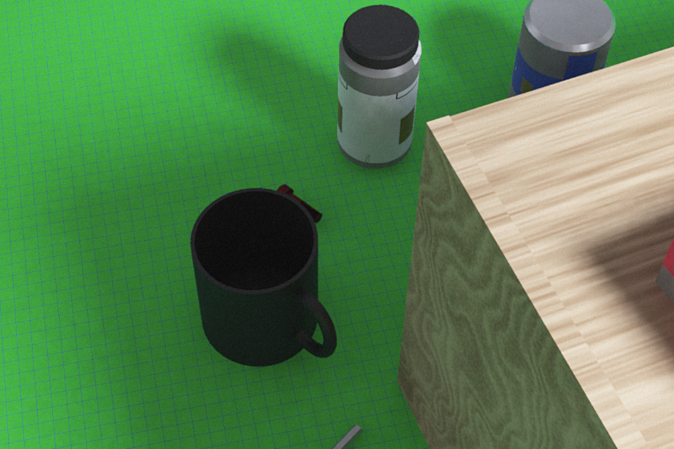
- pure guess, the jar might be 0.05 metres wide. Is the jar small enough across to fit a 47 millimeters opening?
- No.
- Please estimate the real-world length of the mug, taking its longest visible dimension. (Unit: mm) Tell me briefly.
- Along its longest axis, the mug measures 135 millimeters.
